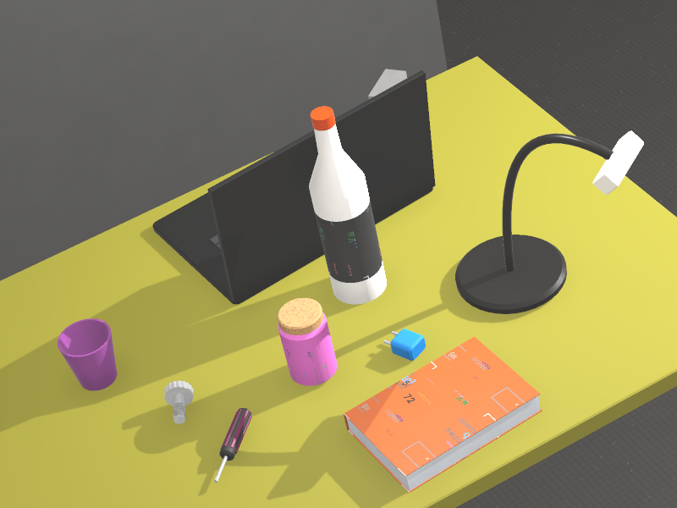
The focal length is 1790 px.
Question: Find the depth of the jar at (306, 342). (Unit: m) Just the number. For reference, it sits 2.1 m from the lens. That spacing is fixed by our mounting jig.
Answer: 2.1

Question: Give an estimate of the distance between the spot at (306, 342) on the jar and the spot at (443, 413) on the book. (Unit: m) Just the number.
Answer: 0.18

